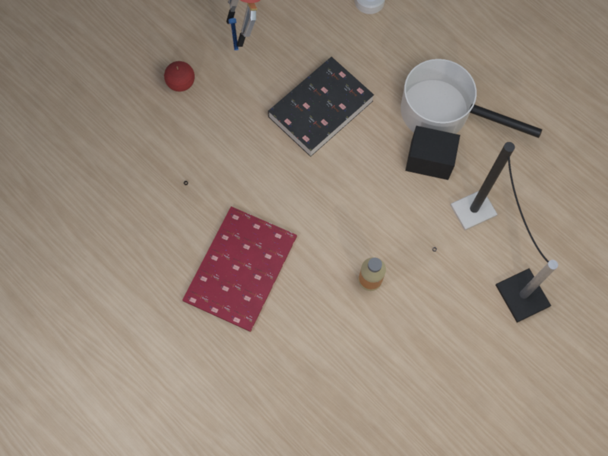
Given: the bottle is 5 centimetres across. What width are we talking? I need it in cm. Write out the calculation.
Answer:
Real size ≈ 5.0 cm (from the question)
So the width is 5.0 cm.
